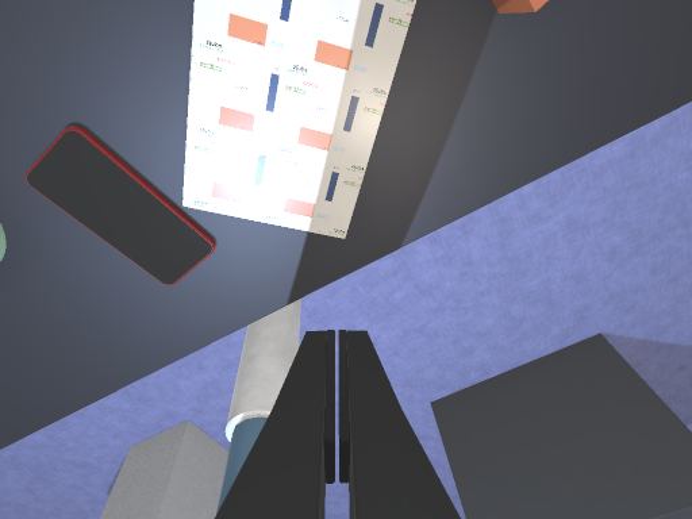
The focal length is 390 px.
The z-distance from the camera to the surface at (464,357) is 1.592m.
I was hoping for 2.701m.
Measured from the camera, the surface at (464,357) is 1.592m away.
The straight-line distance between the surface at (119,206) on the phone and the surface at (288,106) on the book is 0.175m.
